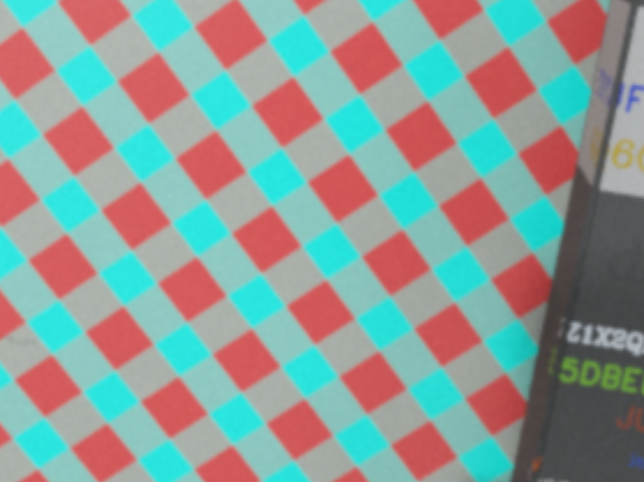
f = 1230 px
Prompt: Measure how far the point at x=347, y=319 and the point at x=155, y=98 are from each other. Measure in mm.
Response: 50 millimeters

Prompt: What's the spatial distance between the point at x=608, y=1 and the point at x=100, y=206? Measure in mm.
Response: 91 millimeters

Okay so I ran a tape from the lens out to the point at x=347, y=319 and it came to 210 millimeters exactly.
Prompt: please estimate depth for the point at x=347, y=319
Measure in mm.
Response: 210 millimeters

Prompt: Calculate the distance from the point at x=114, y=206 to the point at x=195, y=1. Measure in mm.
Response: 37 millimeters

